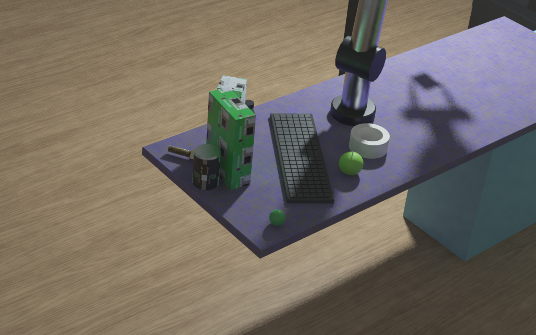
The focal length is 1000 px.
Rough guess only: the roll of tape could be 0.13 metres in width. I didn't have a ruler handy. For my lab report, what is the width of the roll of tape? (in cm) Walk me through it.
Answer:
Distance ≈ 292.8 cm
Edges: (350, 137), (388, 144)
Size in pixels = sqrt((388 - 350)^2 + (144 - 137)^2) = 39 px
Real size = distance * size in pixels / focal length = 292.8 * 39 / 1000 = 11.4 cm
